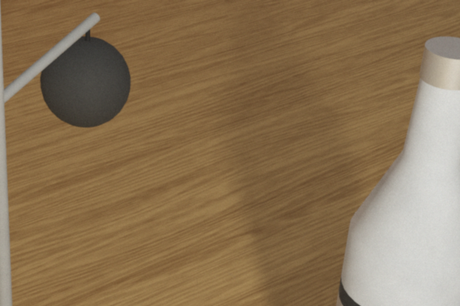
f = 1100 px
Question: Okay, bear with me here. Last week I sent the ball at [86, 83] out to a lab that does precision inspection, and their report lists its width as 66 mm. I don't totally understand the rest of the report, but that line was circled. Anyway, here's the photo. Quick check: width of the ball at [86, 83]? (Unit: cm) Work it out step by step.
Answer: Real size ≈ 6.6 cm (as stated)
There's nothing to calculate: the width is 6.6 cm.
